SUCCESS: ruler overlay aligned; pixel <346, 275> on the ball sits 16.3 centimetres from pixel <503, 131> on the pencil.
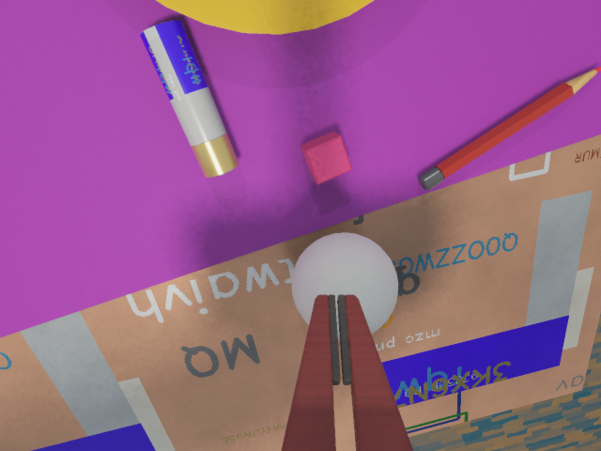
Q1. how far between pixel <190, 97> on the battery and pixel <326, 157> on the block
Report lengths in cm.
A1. 9.2 centimetres

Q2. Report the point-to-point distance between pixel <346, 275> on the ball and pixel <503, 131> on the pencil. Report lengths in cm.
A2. 16.3 centimetres

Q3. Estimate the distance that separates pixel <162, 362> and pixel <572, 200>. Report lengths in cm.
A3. 39.3 centimetres

